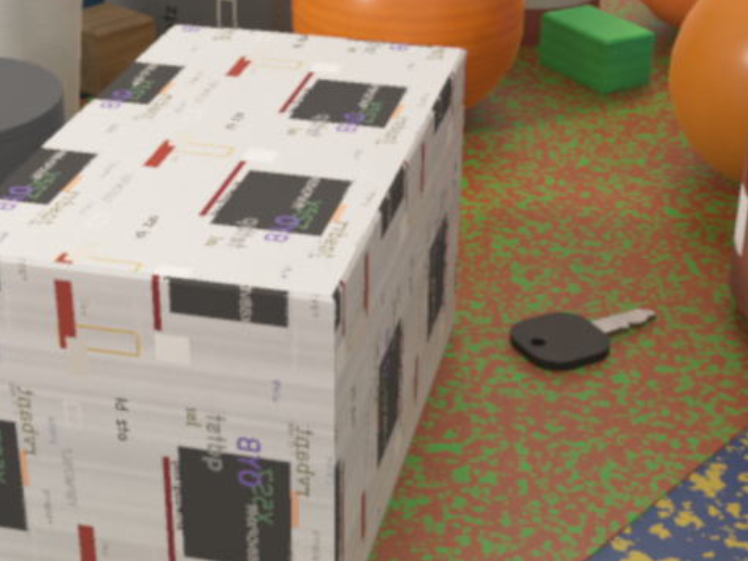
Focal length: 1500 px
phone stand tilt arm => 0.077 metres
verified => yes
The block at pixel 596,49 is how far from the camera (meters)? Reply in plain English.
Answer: Looks like 0.532 metres.
